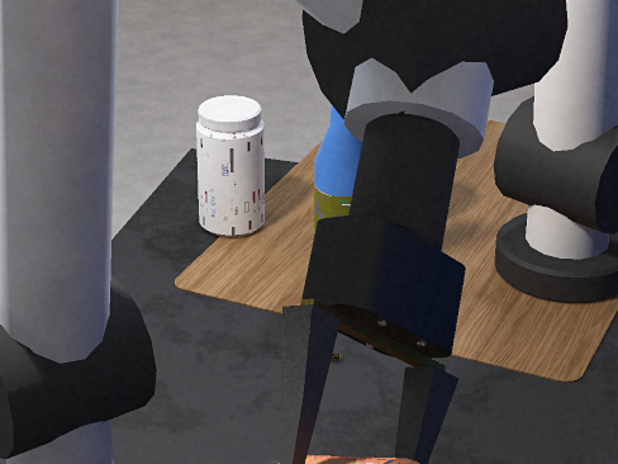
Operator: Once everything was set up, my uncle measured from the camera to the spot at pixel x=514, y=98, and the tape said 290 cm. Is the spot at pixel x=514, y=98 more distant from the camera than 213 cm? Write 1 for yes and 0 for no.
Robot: 1
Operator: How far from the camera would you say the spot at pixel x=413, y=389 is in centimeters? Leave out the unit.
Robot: 68.8
